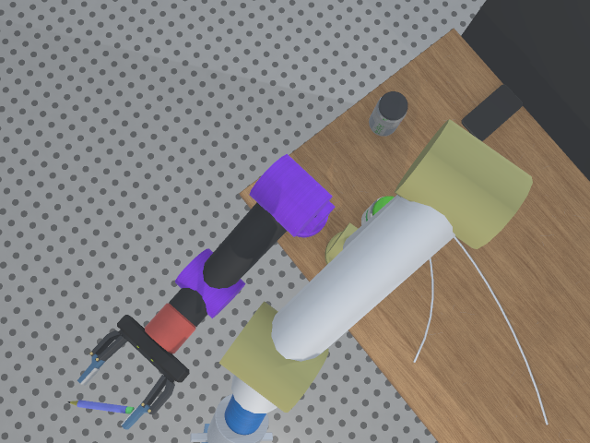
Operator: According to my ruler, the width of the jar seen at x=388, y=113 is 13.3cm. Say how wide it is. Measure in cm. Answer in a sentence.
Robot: The jar seen at x=388, y=113 measures 13.3cm across.
